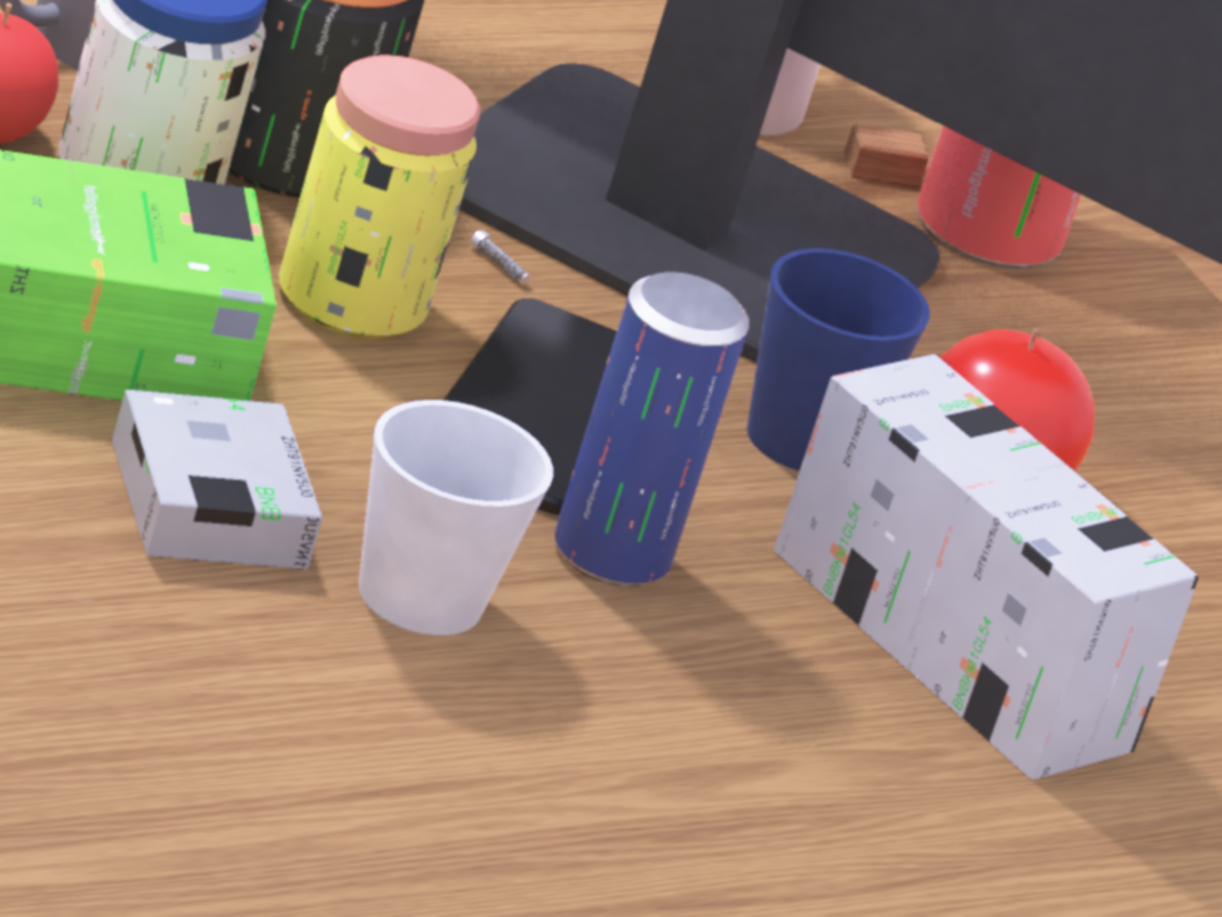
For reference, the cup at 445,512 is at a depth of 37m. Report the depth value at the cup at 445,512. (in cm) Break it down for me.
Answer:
37m can't be right, so I'll go by the picture.
Real size ≈ 9.8 cm
Edge pixels: (382, 616), (484, 412)
Size in the image = √((484 - 382)² + (616 - 412)²) = 228 px
Focal length ≈ 6700 px
Distance from the camera = focal length × real size / size in the image = 6700 × 9.8 / 228 = 288.0 cm
